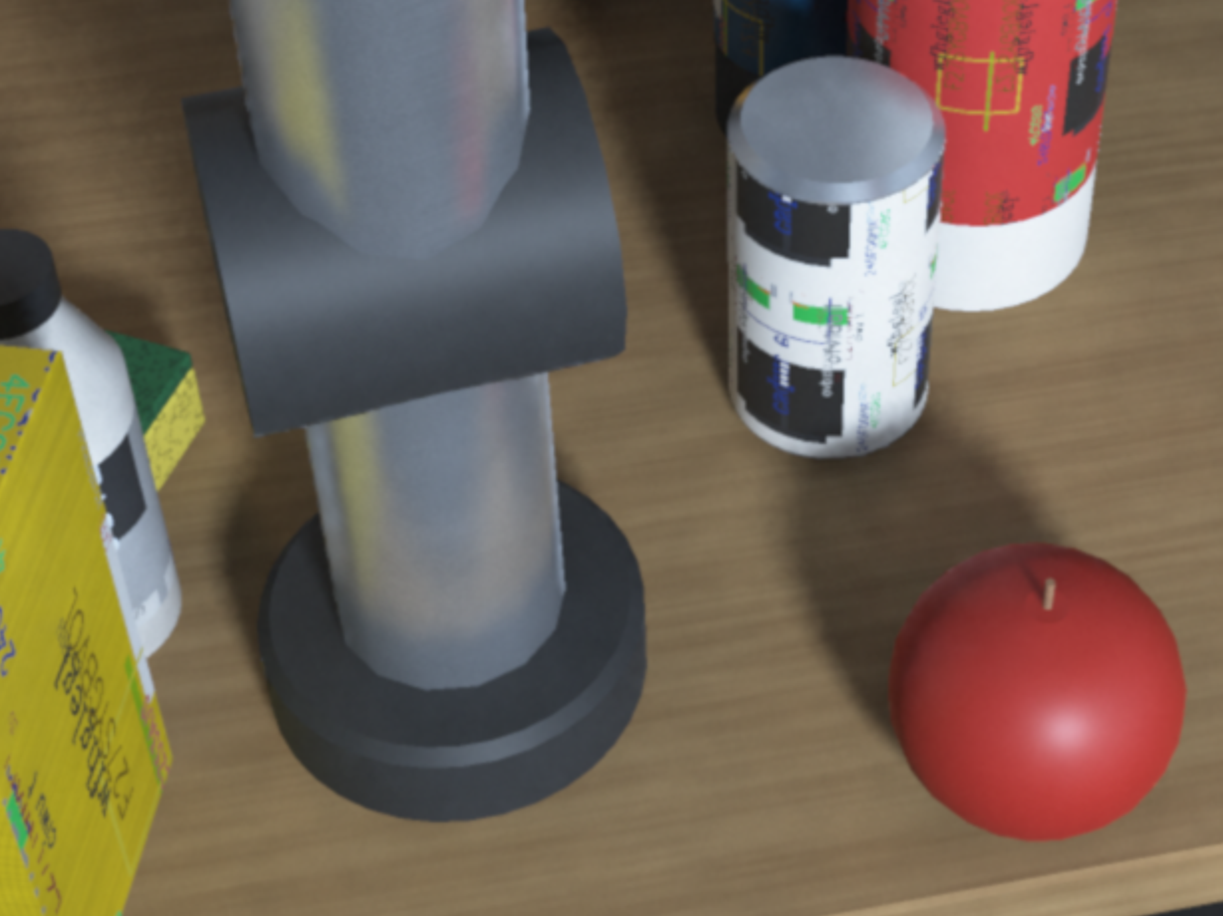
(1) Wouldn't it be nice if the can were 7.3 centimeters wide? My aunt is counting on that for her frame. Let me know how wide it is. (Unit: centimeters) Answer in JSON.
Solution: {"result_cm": 6.3}
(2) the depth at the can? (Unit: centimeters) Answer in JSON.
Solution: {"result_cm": 76.4}
